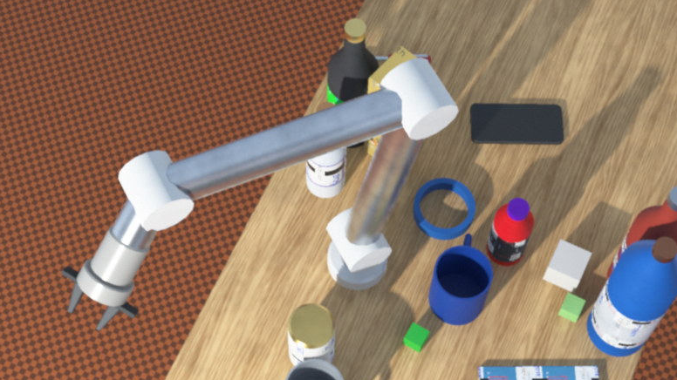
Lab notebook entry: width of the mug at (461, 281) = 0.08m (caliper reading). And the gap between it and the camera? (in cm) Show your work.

Actual span ~ 8.0 cm, as given
Endpoints: (434, 272), (490, 286)
Span in pixels = sqrt((490 - 434)**2 + (286 - 272)**2) = 58 px
Focal length ~ 1340 px
Depth = focal length * actual span / span in pixels = 1340 * 8.0 / 58 = 184.8 cm
